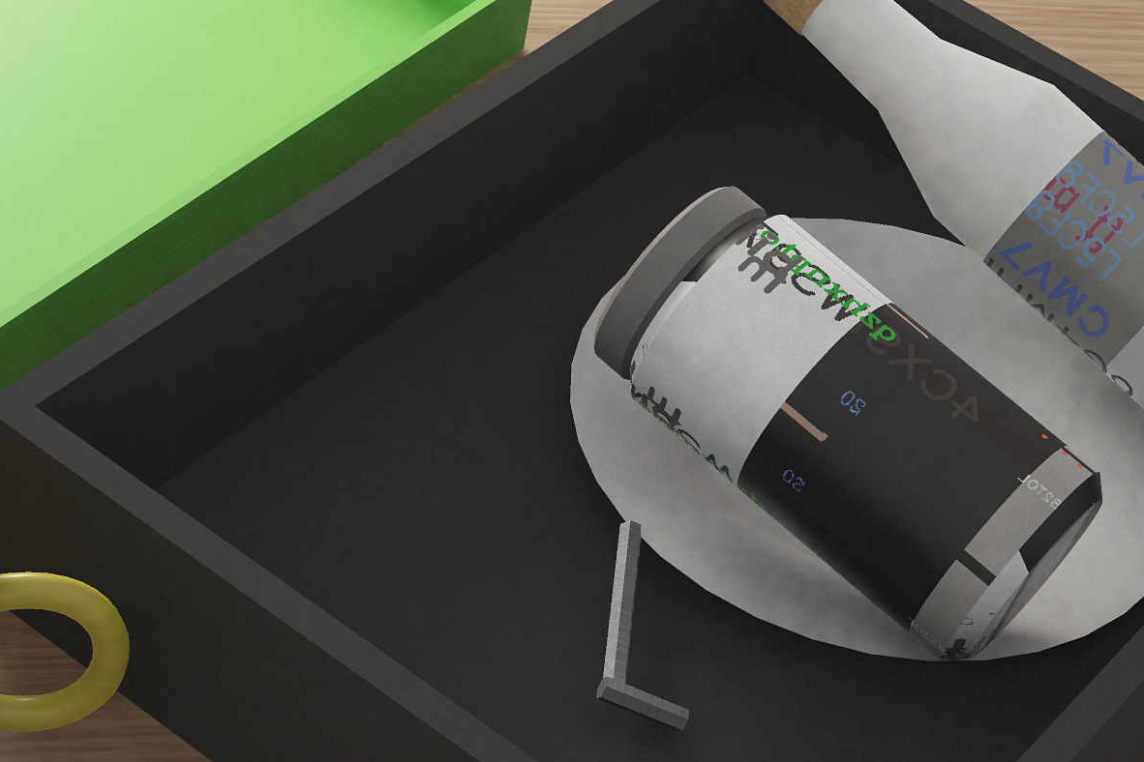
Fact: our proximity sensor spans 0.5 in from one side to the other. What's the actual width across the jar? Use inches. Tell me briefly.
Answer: Just about 2.9 in.
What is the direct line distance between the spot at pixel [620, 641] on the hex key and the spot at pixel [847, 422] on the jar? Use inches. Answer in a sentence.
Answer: I'd say 3.7 in.
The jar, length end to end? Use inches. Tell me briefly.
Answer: Roughly 6.2 in at its longest.
